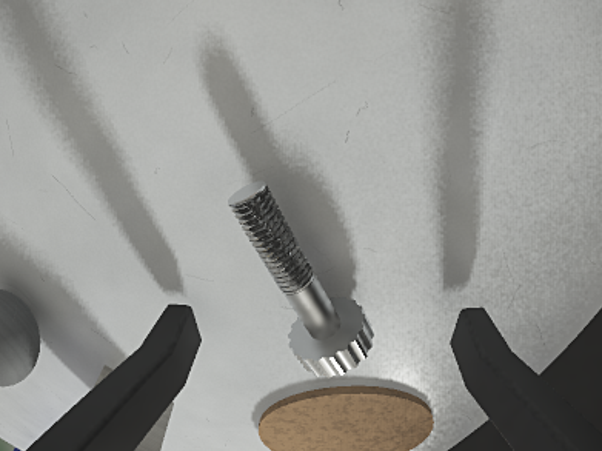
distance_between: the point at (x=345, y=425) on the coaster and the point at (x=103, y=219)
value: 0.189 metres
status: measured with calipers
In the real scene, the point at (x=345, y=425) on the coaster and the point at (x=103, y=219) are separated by 0.189 metres, point to point.
